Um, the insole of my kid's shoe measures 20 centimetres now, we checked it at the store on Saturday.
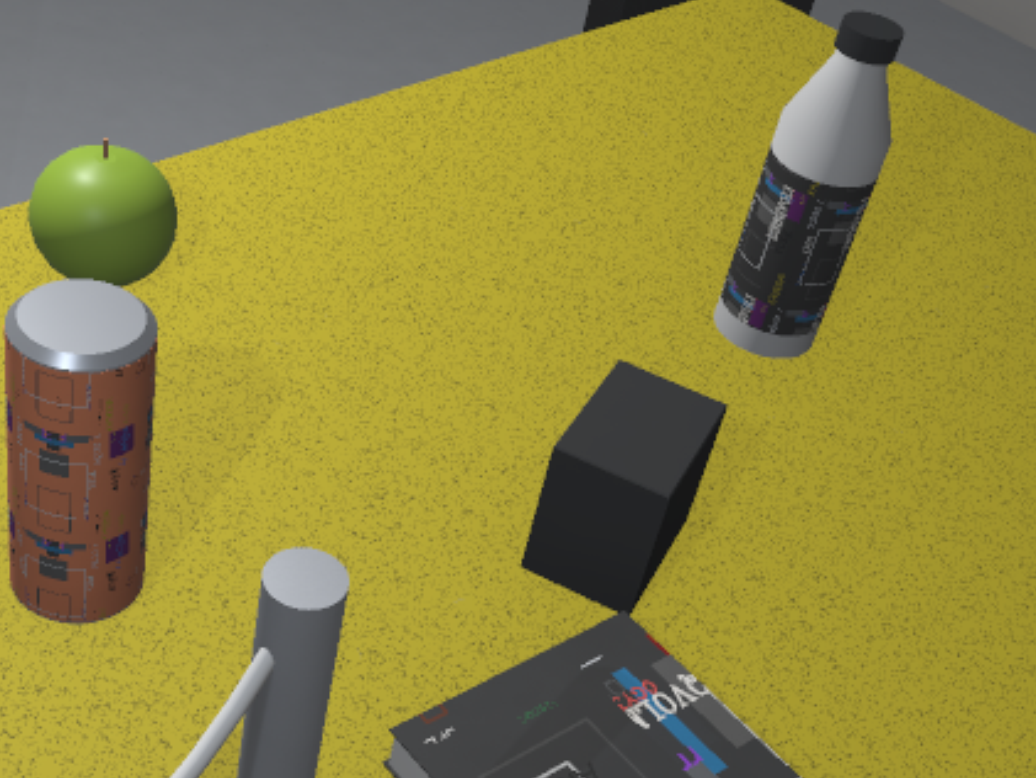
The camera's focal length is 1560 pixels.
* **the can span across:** 5 centimetres.
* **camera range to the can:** 56 centimetres.
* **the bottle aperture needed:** 6 centimetres.
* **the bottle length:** 18 centimetres.
